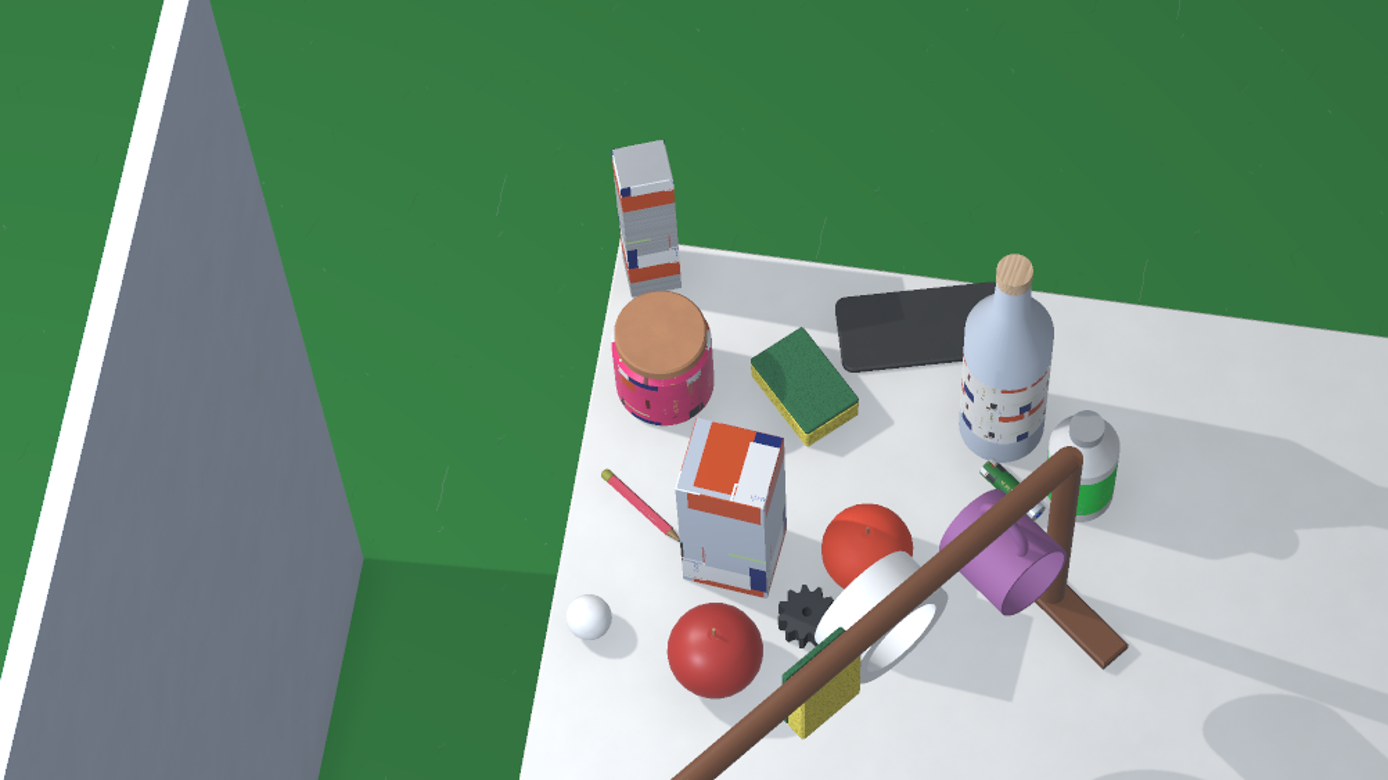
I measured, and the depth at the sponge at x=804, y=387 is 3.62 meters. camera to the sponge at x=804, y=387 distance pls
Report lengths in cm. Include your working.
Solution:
Distance = 362.0 cm, as given
No estimate is needed, so the answer is 362.0 cm.
